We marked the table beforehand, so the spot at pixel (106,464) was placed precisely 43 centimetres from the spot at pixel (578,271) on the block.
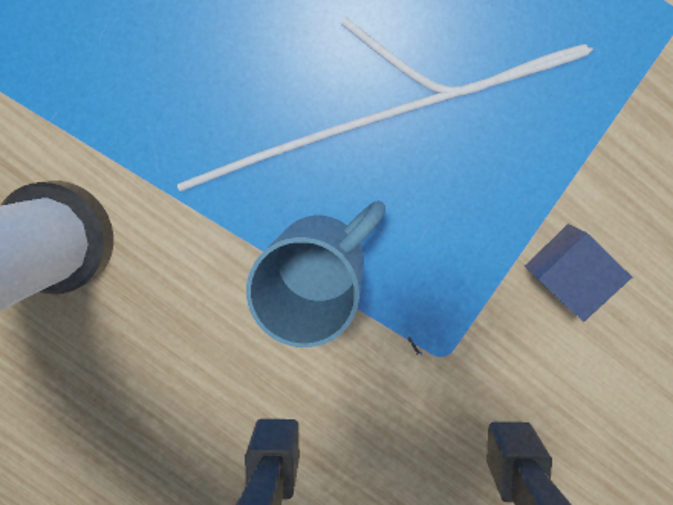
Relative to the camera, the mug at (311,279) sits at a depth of 50.1 centimetres.
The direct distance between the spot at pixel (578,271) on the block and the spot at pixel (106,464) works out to 43 centimetres.
